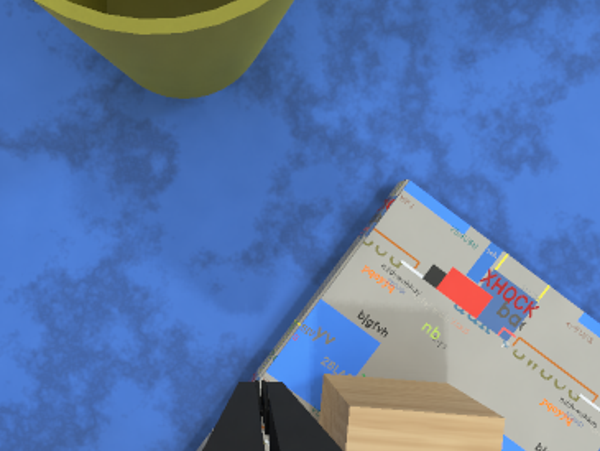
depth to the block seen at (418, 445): 16 centimetres.
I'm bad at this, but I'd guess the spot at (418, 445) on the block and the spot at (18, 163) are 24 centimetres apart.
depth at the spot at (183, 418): 19 centimetres.
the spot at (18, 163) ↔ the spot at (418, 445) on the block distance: 17 centimetres.
